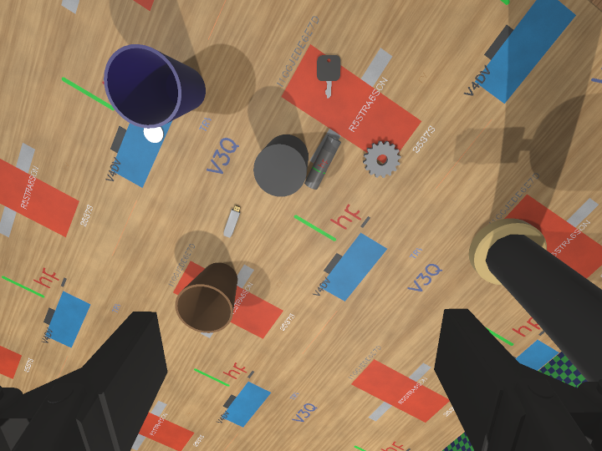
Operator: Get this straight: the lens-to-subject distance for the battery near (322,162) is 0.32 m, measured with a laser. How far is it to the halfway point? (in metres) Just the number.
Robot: 0.16
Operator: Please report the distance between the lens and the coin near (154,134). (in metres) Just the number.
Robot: 0.33
